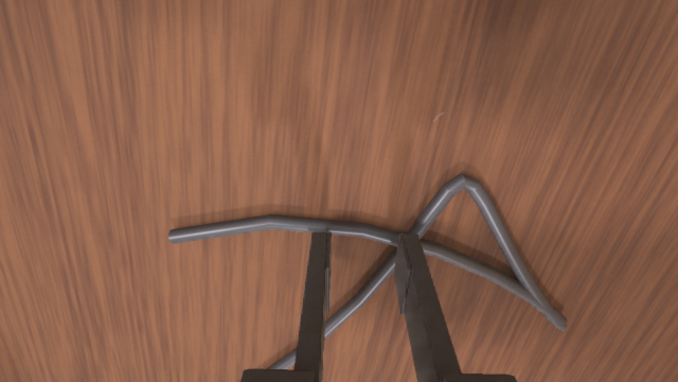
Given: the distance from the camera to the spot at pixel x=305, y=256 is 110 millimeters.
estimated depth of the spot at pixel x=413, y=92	88 millimeters.
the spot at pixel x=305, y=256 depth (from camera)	110 millimeters.
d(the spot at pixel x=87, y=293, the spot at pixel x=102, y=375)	41 millimeters.
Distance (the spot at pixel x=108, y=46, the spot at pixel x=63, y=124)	26 millimeters.
